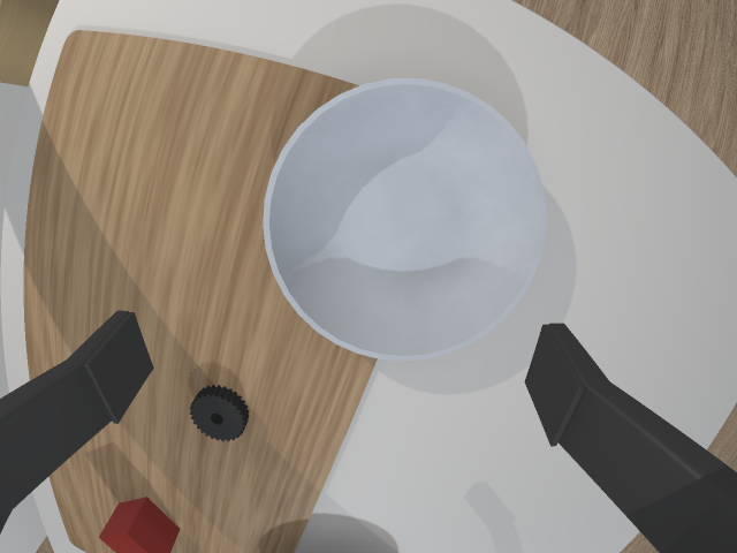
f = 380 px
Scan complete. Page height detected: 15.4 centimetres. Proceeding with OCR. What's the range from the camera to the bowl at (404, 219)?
19.4 centimetres

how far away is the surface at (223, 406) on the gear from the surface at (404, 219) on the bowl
15.4 centimetres

